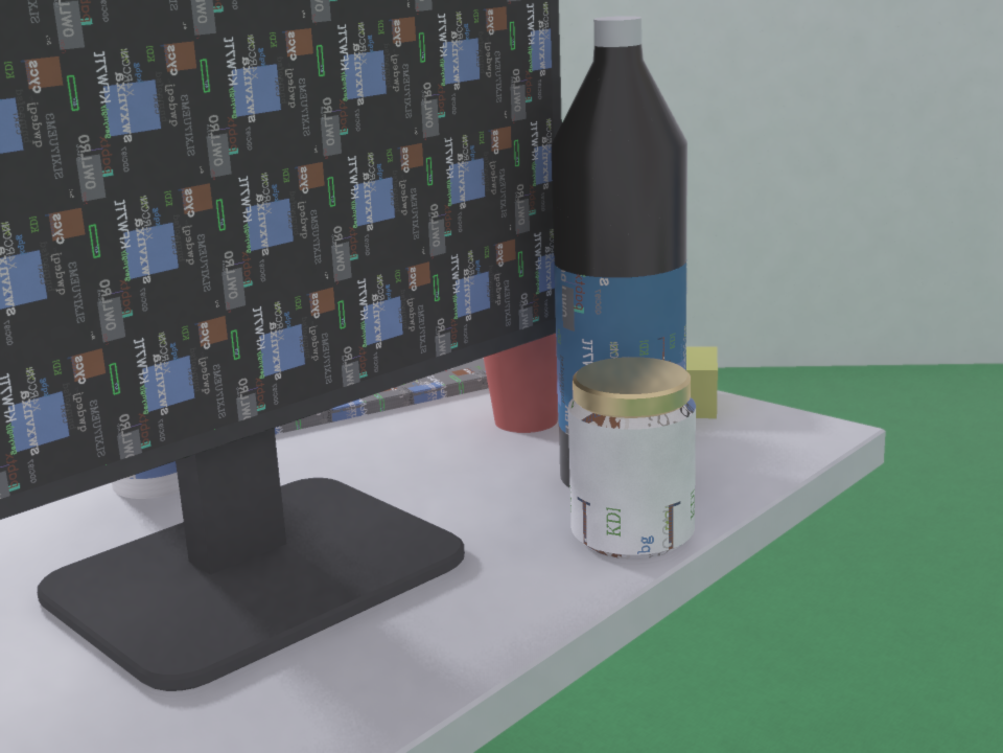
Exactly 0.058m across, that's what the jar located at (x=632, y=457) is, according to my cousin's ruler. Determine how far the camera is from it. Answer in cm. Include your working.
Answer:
True span ≈ 5.8 cm, as given
Endpoints: (569, 457), (695, 457)
Span in the image = 695 − 569 = 126 px
Focal length ≈ 1330 px
Distance = focal length × true span ÷ span in the image = 1330 × 5.8 ÷ 126 = 61.2 cm
